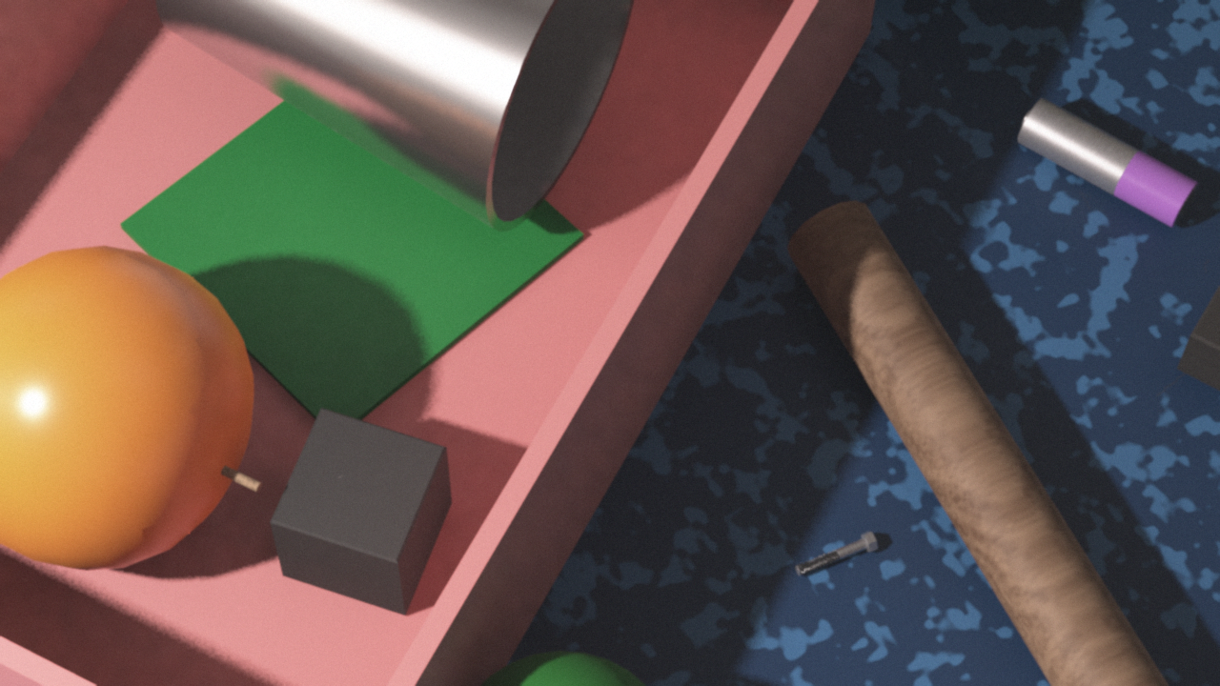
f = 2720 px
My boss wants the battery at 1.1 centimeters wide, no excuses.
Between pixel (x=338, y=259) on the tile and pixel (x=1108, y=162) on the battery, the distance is 21.4 centimeters.
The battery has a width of 1.4 centimeters.
